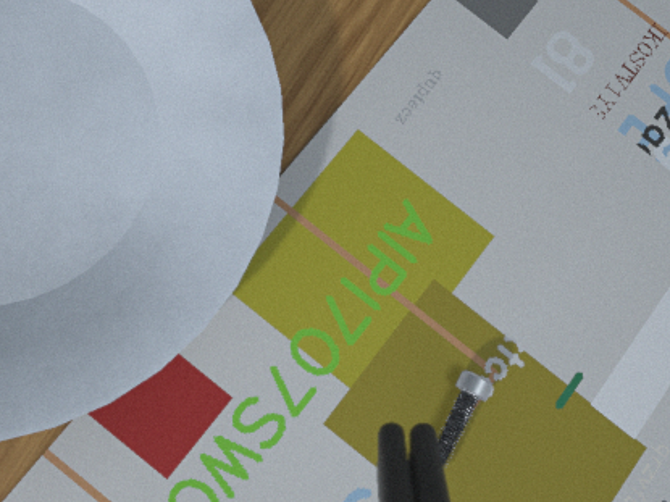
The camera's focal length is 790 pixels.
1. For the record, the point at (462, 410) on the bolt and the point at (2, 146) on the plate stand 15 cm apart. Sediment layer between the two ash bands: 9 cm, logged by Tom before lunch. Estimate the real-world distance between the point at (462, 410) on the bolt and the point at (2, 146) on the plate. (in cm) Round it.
15 cm
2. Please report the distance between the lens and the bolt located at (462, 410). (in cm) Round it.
22 cm
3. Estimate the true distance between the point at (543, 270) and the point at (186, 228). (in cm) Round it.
11 cm
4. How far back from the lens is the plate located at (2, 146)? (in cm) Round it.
23 cm
